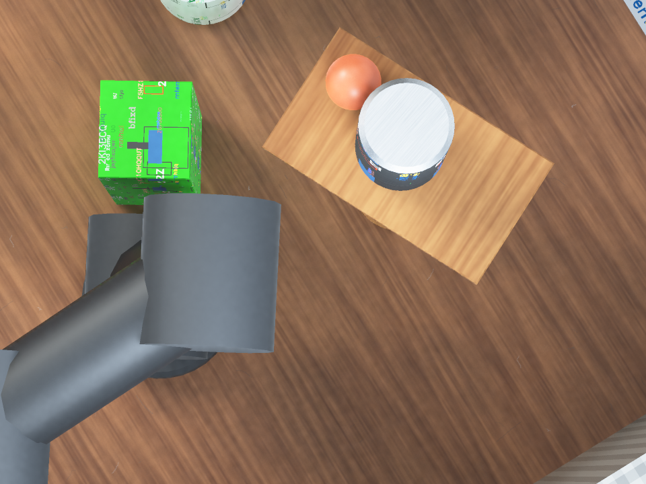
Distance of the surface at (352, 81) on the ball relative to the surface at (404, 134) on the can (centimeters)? ~10 centimetres
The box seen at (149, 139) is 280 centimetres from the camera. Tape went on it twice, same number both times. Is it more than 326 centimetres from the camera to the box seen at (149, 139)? no
